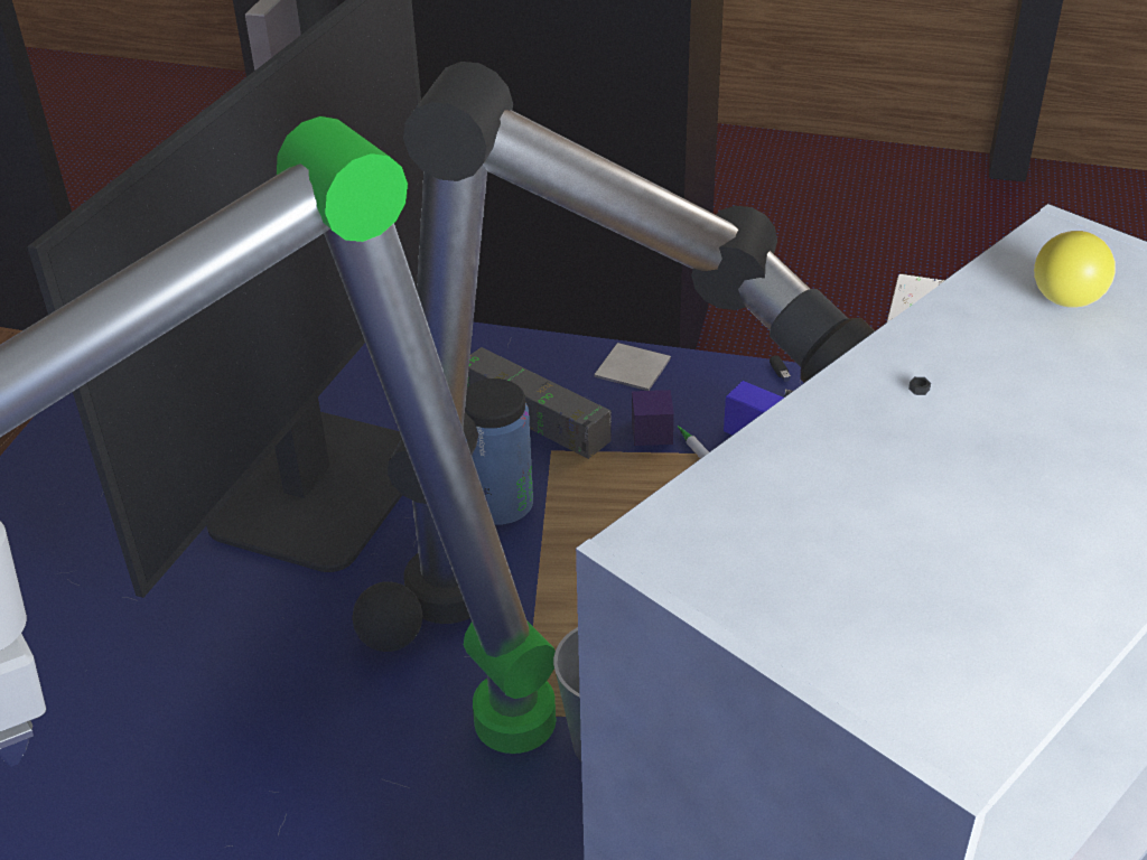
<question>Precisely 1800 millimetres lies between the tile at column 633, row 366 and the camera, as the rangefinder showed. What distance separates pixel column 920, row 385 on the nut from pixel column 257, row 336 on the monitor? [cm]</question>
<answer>80.2 cm</answer>
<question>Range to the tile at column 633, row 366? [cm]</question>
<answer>180 cm</answer>
